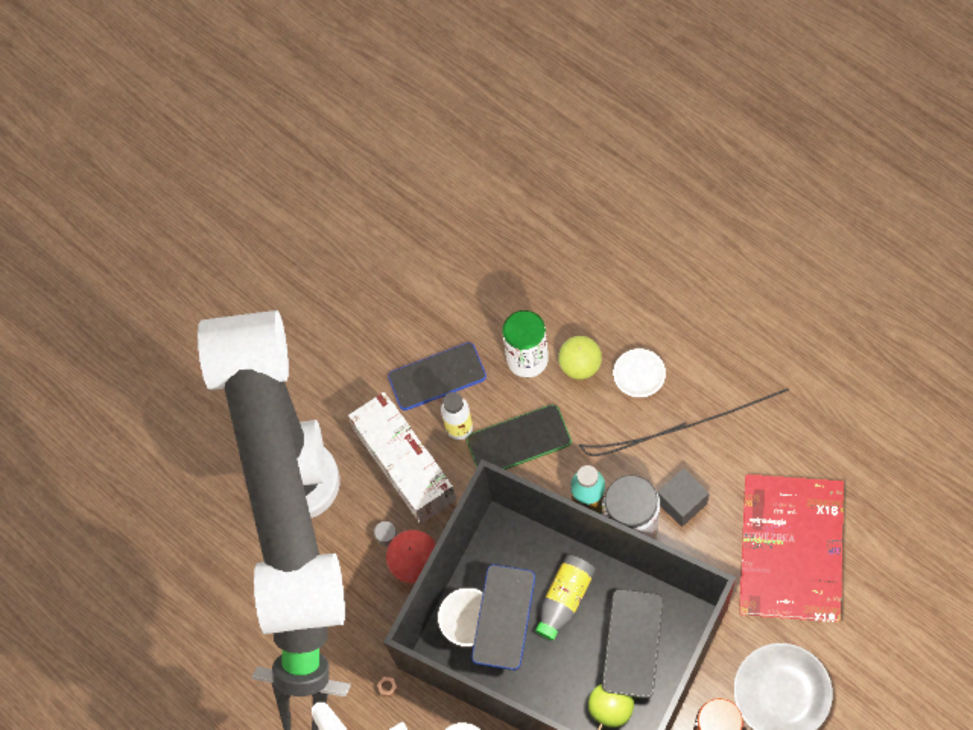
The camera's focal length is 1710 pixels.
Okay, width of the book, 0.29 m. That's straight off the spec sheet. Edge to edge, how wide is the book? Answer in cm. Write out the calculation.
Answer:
Physical size = 29.0 cm (from the question)
So the width is 29.0 cm.
